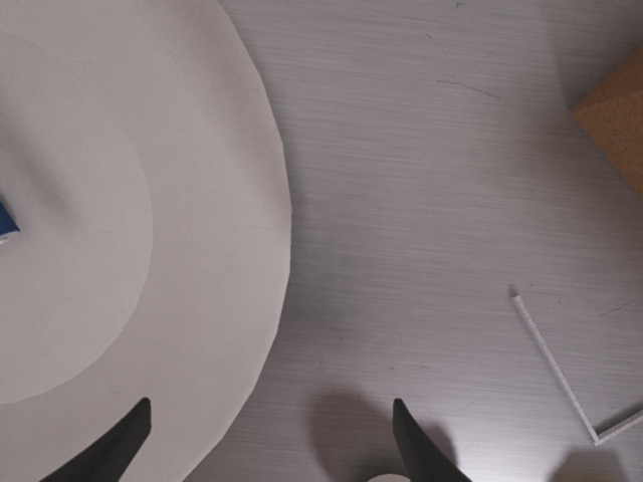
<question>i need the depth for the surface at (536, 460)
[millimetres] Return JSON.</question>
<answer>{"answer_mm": 200}</answer>
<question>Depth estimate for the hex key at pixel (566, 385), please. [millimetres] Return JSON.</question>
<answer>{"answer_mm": 193}</answer>
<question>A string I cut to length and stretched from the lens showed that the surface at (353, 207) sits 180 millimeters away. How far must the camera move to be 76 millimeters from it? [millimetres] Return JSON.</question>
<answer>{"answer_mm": 104}</answer>
